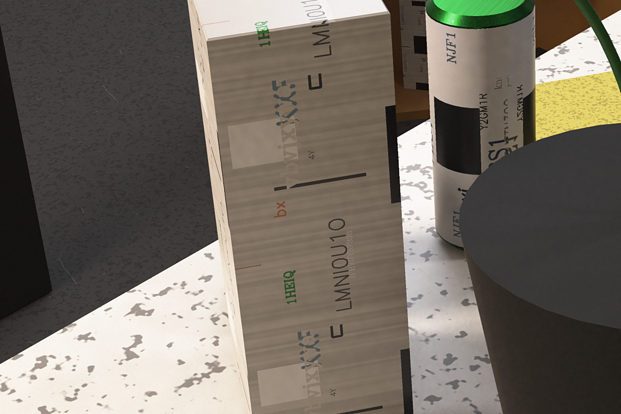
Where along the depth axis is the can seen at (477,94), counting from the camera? It's 30.2 inches away.
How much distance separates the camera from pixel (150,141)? Depth: 102.3 inches.
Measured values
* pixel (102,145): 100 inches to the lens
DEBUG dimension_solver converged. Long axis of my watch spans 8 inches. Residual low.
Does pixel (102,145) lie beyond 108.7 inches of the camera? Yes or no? No
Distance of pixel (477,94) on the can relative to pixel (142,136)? Straight line: 72.5 inches.
